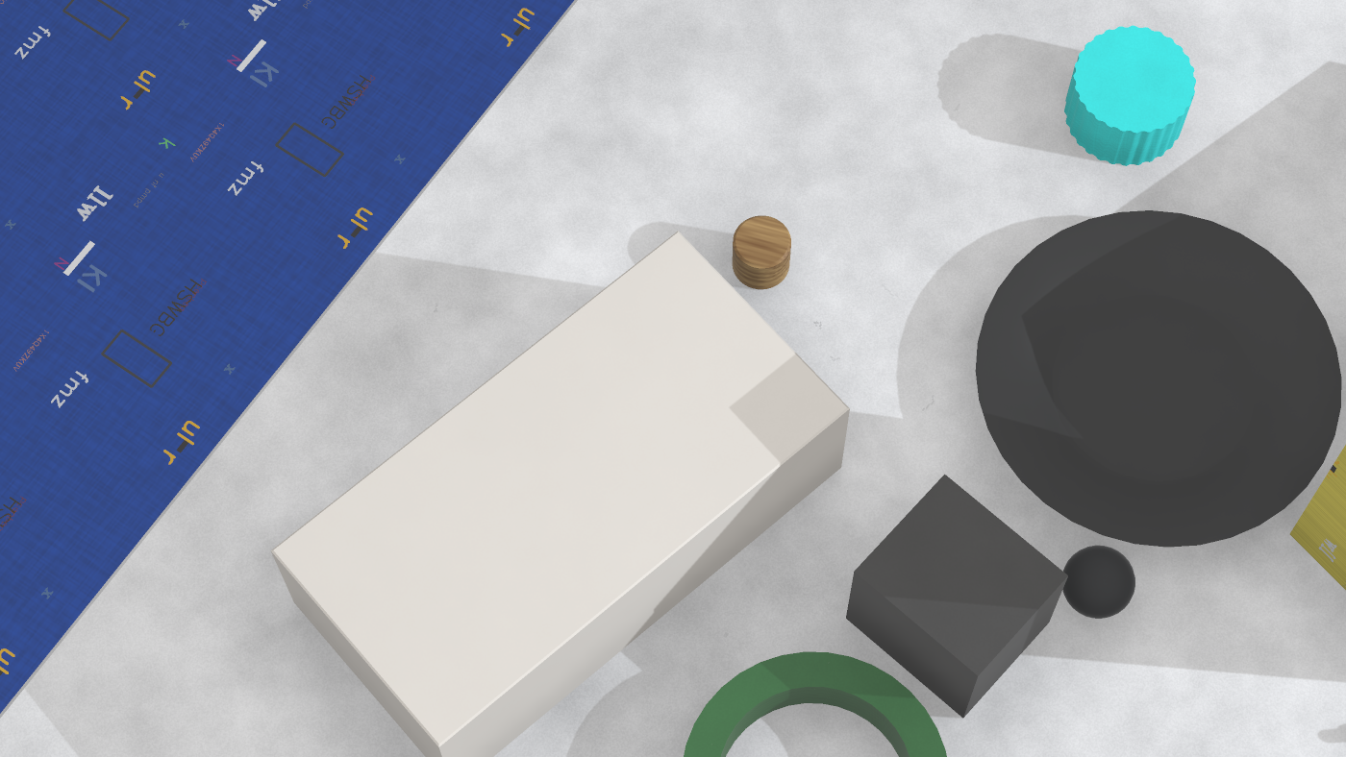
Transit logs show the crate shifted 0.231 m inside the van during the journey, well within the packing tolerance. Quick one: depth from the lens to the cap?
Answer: Approximately 1.14 m.
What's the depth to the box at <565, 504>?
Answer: Approximately 1.031 m.
